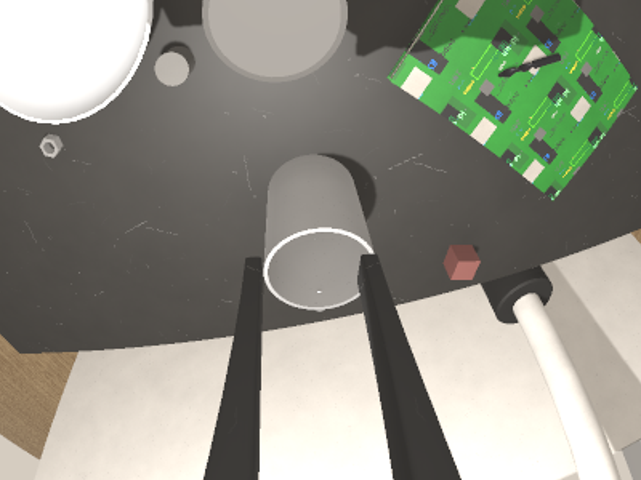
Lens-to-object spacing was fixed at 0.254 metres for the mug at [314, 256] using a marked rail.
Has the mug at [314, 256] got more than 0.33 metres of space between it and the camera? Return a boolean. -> False
